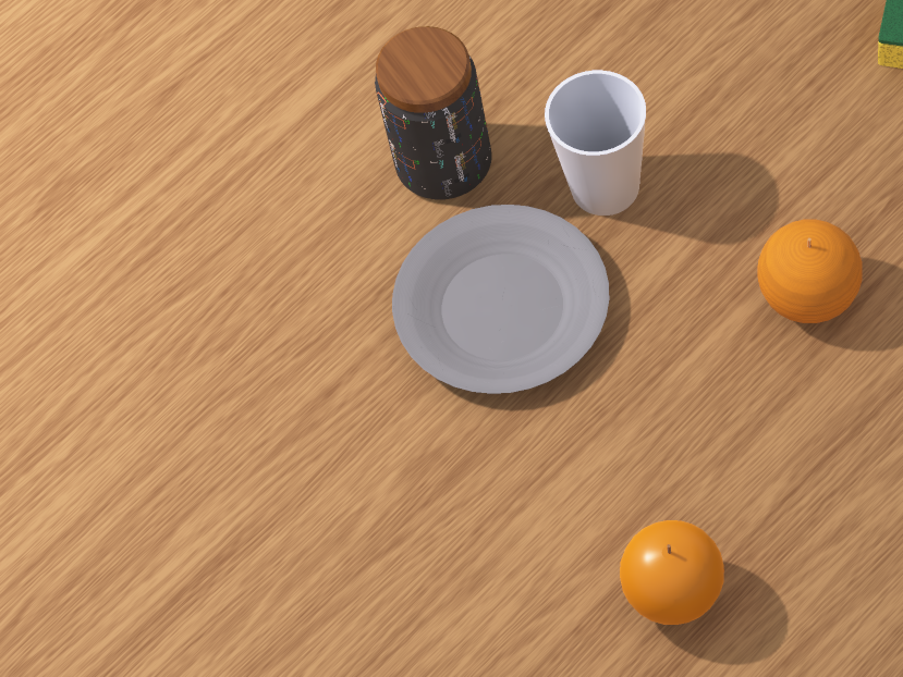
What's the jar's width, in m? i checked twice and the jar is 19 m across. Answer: About 0.07 m, going by the photo. Is 19 m a typo?
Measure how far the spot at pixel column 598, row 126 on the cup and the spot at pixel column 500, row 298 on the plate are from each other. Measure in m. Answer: Roughly 0.15 m.
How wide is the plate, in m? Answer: It measures about 0.16 m.
